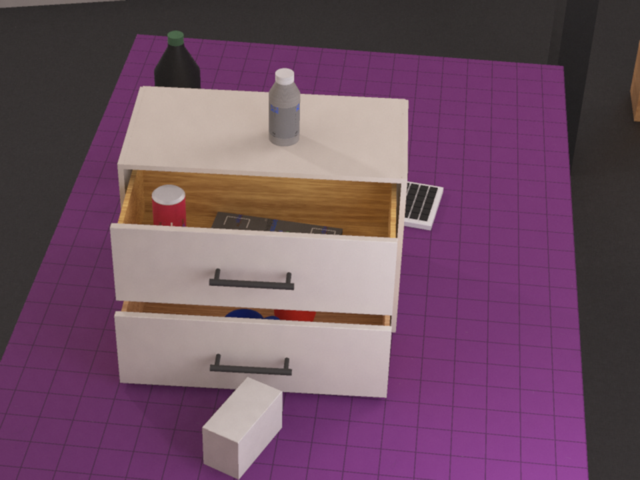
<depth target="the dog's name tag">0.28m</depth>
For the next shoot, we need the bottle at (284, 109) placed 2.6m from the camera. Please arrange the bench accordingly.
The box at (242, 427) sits 2.15m from the camera.
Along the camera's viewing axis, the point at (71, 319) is 2.46m out.
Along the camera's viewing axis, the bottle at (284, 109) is 2.28m out.
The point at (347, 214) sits 2.42m from the camera.
